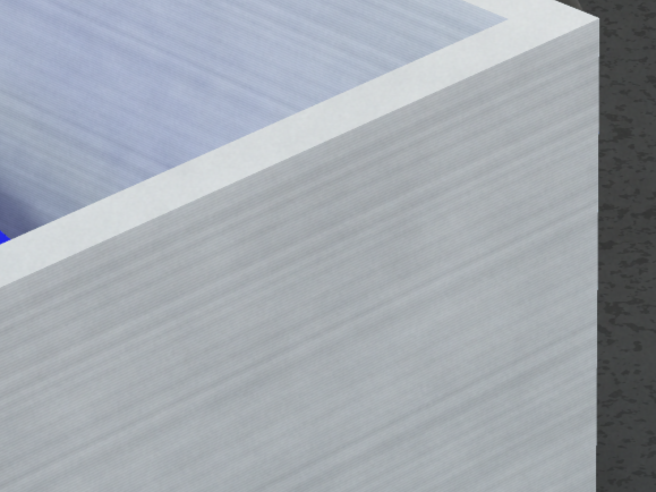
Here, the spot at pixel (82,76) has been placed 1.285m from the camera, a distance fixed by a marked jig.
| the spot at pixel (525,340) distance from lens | 1.192m |
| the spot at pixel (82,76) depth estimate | 1.285m |
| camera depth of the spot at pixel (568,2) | 1.275m |
